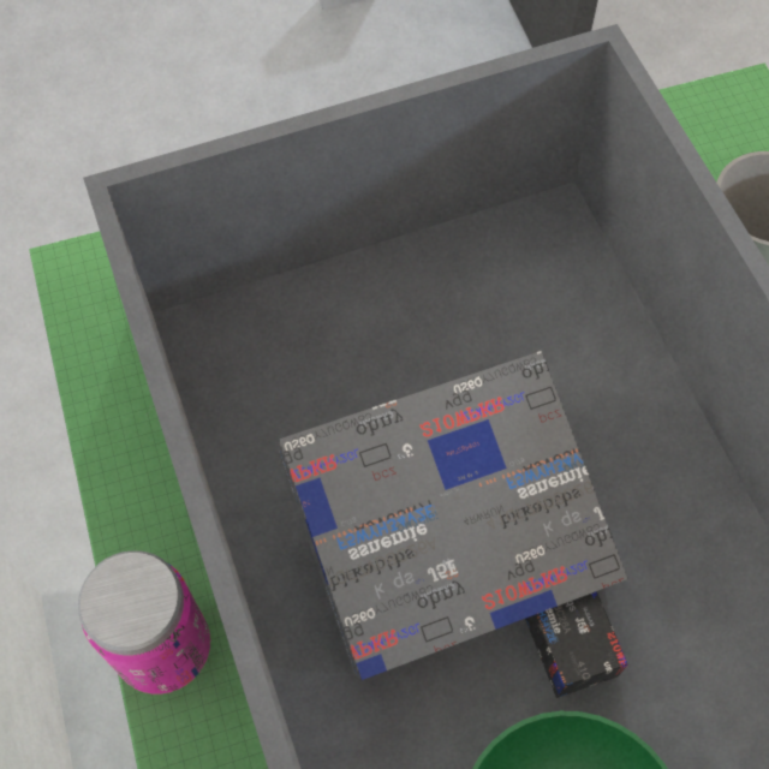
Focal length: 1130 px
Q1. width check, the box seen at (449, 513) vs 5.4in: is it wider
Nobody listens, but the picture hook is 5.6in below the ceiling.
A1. yes

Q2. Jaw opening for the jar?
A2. approx. 2.6in

